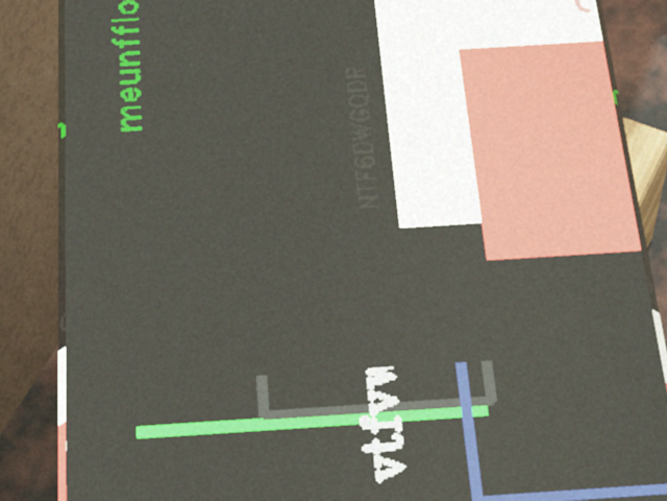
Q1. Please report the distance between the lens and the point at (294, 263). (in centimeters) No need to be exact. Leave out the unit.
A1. 21

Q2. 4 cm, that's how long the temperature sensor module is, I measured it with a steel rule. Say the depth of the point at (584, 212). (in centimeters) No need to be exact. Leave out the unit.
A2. 21

